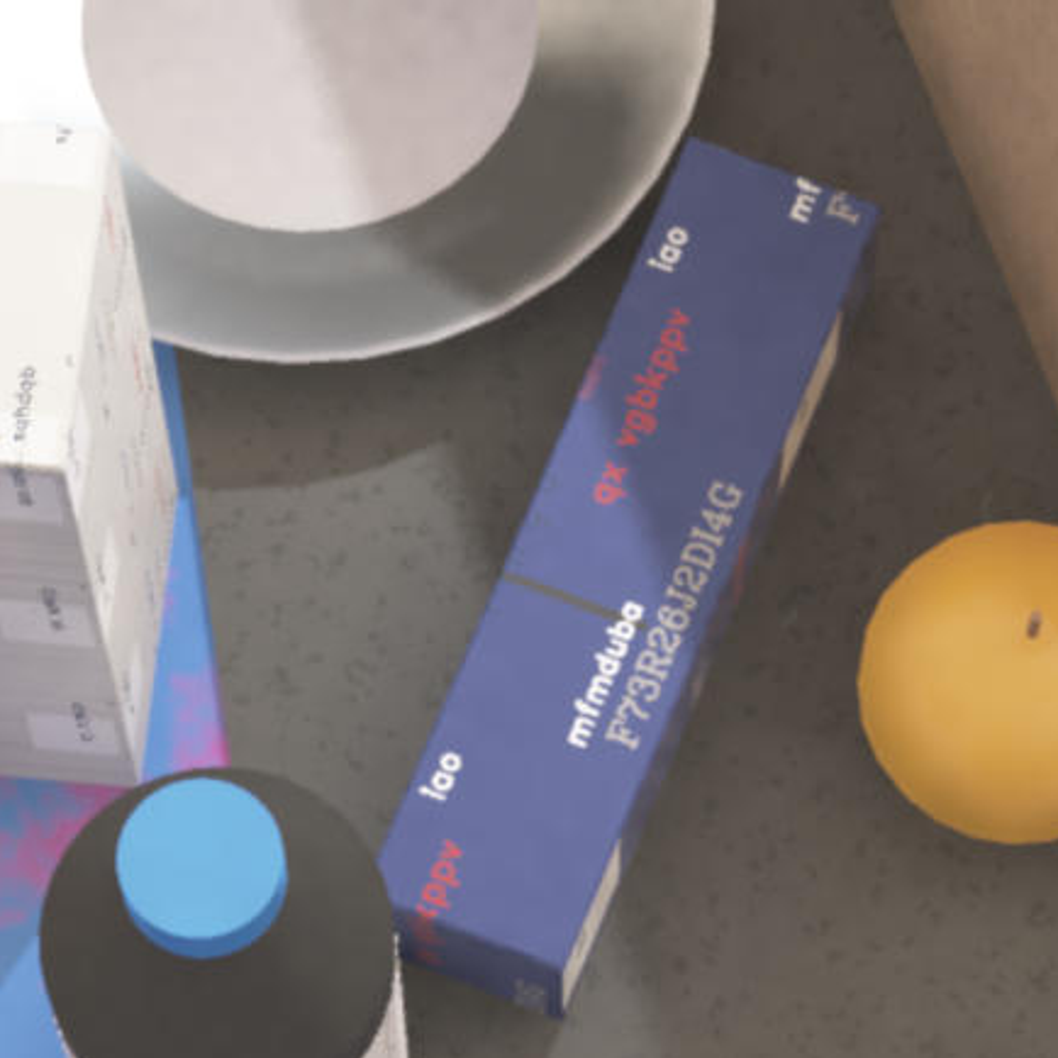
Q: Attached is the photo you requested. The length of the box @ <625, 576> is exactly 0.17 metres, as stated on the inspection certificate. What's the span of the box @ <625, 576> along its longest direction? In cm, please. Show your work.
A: Real size = 17.0 cm (from the question)
No estimate is needed, so the answer is 17.0 cm.
